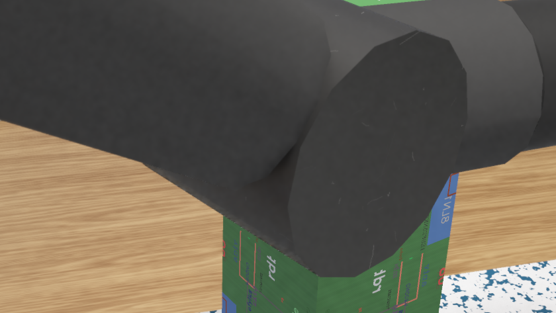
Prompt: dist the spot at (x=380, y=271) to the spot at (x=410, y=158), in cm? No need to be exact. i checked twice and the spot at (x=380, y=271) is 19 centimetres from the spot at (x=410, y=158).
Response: The straight-line distance between the spot at (x=380, y=271) and the spot at (x=410, y=158) is 19 centimetres.

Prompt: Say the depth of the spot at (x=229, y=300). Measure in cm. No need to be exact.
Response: The distance between the lens and the spot at (x=229, y=300) is 58 centimetres.

